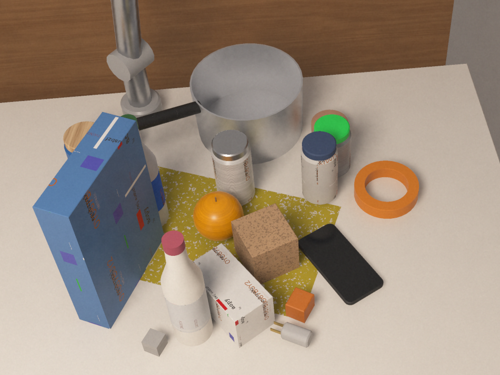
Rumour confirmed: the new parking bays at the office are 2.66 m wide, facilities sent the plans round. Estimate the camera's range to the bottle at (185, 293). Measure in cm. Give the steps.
Physical span ≈ 5.7 cm
Edge pixels: (163, 293), (203, 283)
Span in the image = √((203 − 163)² + (293 − 283)²) = 41 px
Focal length ≈ 860 px
Depth = focal length × physical span / span in the image = 860 × 5.7 / 41 = 119.6 cm
